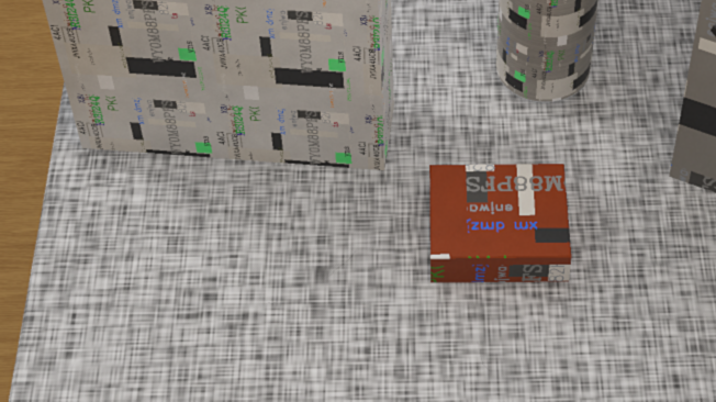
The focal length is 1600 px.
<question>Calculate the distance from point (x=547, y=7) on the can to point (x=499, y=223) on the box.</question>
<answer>About 14.2 cm</answer>
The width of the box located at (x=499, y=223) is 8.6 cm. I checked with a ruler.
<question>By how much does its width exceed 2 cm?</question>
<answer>6.6 cm</answer>
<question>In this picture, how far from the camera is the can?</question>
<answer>About 102.7 cm</answer>
